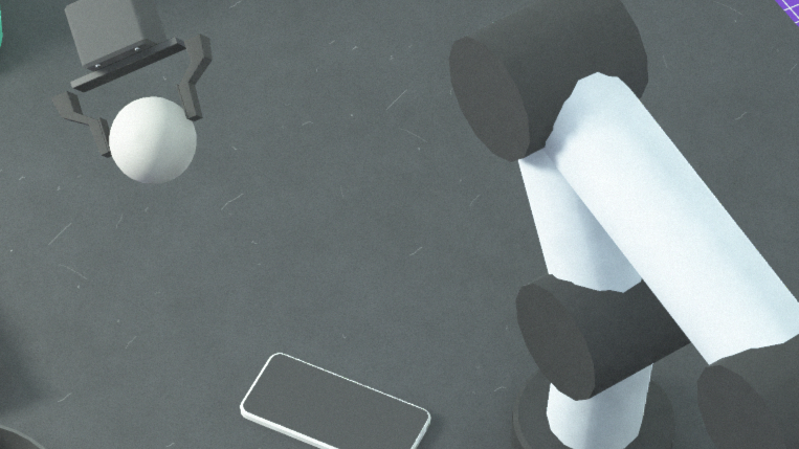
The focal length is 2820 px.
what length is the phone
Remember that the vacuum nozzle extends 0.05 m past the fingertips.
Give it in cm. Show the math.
Depth ≈ 233.4 cm
Edge pixels: (254, 381), (416, 446)
Apparent size = √((416 − 254)² + (446 − 381)²) = 175 px
Real size = depth × apparent size ÷ focal length = 233.4 × 175 ÷ 2820 = 14.5 cm
